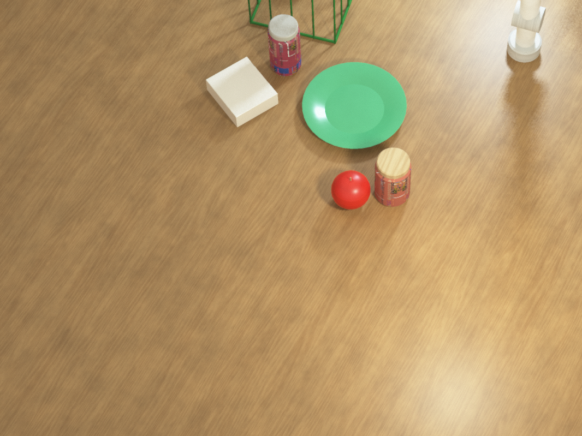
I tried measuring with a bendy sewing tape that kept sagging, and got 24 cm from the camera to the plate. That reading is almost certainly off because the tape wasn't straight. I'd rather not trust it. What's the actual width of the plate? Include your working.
Depth ≈ 316.1 cm
Opposite edges: (302, 105), (406, 105)
Size in pixels = 406 − 302 = 104 px
Focal length ≈ 1580 px
True size = depth × size in pixels / focal length = 316.1 × 104 / 1580 = 20.8 cm
